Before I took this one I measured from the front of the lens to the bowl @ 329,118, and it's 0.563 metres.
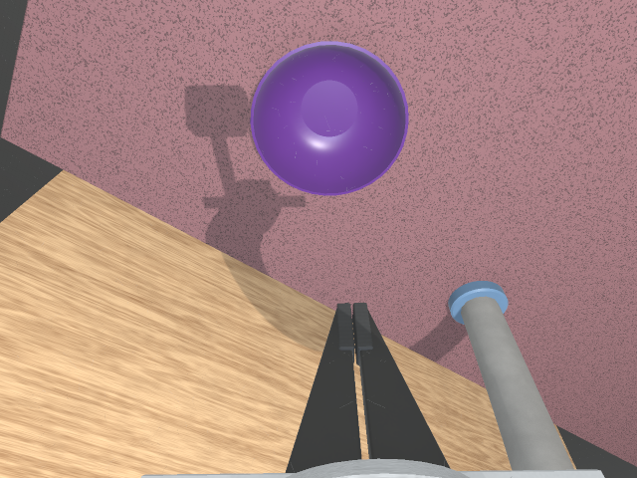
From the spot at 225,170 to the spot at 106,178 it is 0.209 metres.
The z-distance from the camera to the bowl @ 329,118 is 0.563 metres.
